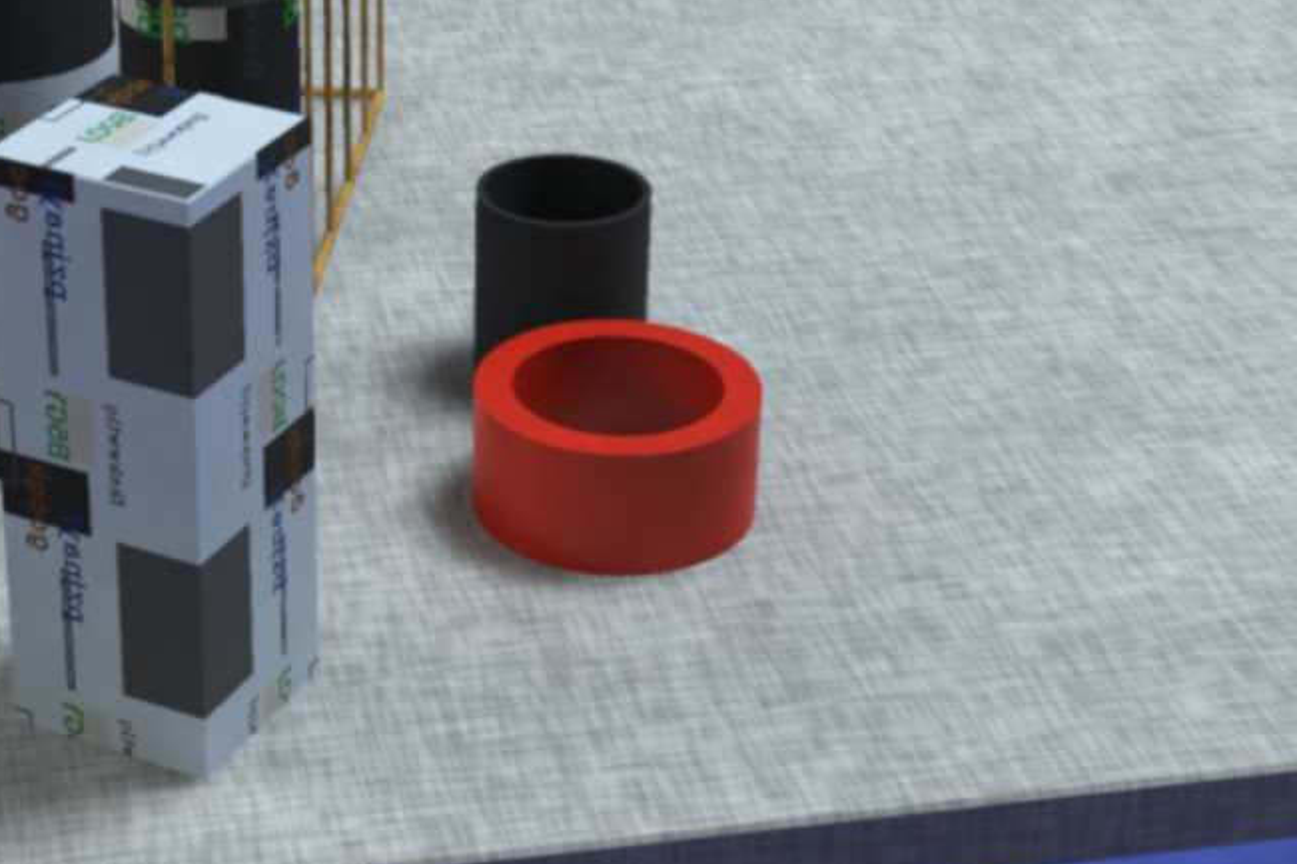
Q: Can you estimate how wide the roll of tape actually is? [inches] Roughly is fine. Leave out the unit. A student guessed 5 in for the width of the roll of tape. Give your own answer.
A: 4
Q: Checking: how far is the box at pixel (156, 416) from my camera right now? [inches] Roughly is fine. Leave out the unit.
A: 36
